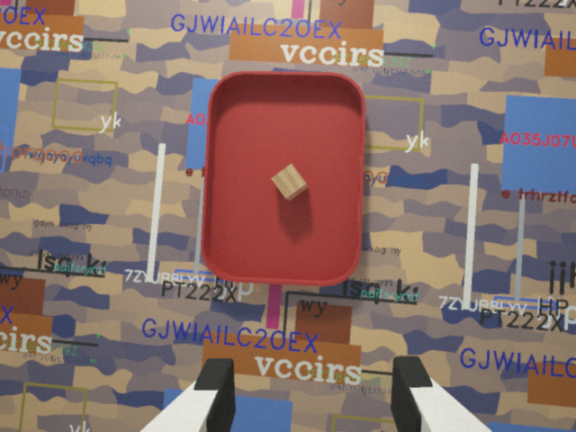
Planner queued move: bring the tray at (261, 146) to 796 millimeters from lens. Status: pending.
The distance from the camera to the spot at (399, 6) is 420 millimeters.
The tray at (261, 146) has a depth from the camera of 435 millimeters.
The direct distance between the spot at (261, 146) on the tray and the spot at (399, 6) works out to 247 millimeters.
